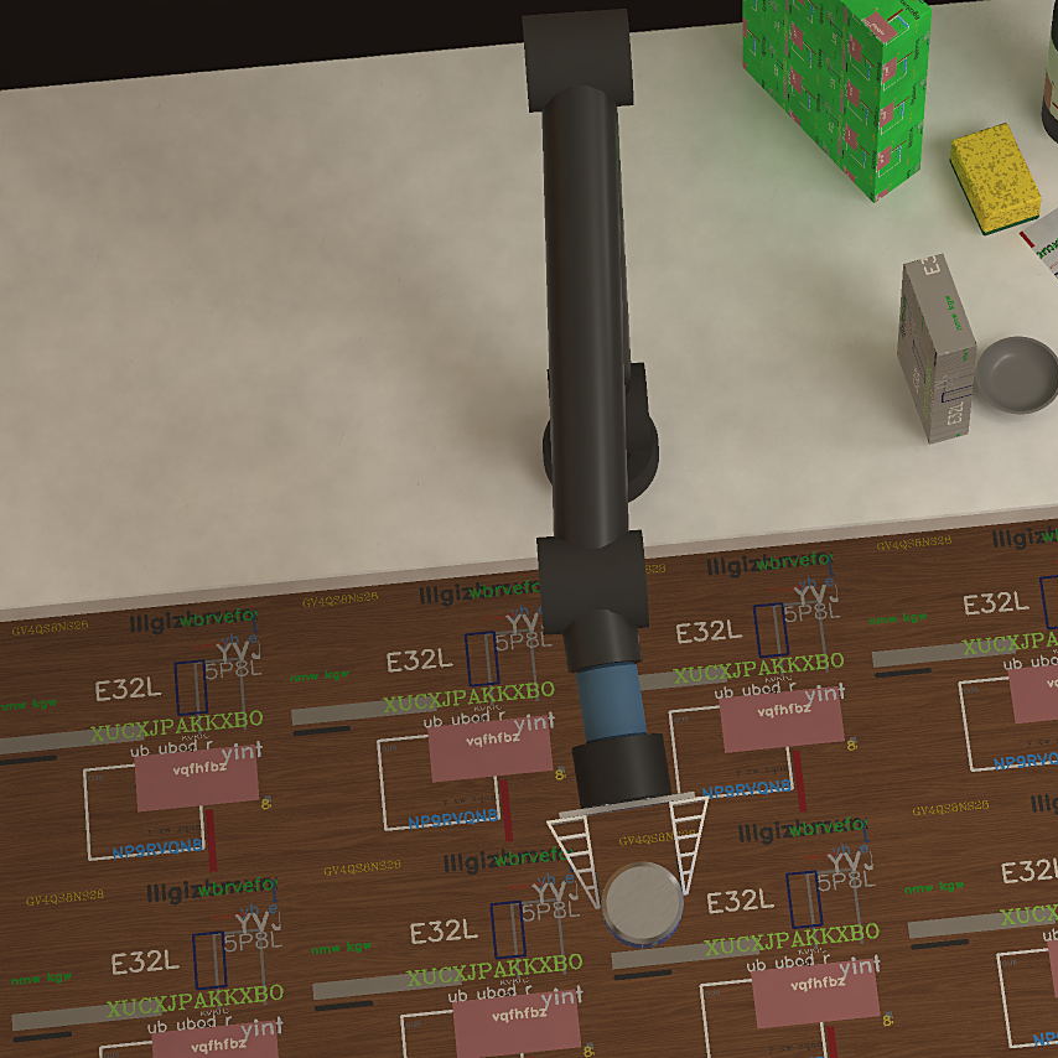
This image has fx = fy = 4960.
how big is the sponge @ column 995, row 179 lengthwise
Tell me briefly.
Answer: 0.1 m or so.
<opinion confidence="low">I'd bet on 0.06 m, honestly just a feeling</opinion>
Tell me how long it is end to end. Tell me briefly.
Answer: That's around 0.1 m.
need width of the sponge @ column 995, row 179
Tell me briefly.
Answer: I'd put it at 0.06 m.
